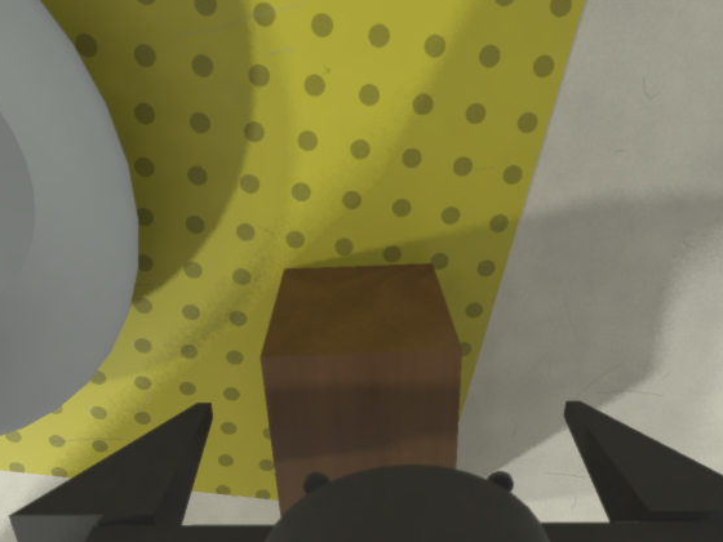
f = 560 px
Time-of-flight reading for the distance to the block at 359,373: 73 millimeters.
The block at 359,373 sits 73 millimeters from the camera.
